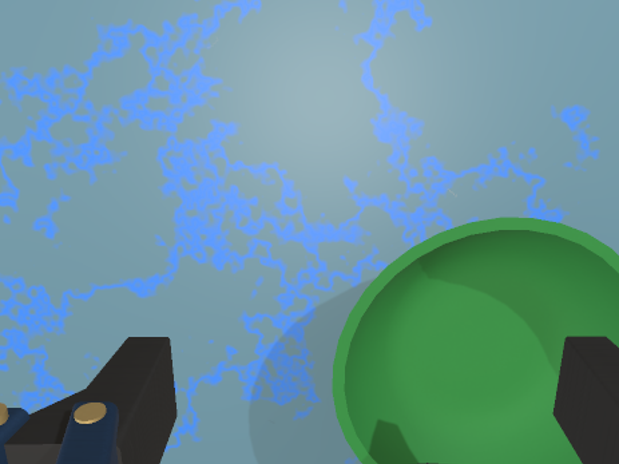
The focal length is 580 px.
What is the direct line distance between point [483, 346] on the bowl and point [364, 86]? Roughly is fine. 8cm
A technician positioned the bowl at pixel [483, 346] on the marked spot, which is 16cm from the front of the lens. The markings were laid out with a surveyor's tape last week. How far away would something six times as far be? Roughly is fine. 96cm
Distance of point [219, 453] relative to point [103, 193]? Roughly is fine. 8cm
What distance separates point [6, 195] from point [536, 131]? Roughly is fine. 14cm
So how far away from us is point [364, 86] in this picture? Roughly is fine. 14cm
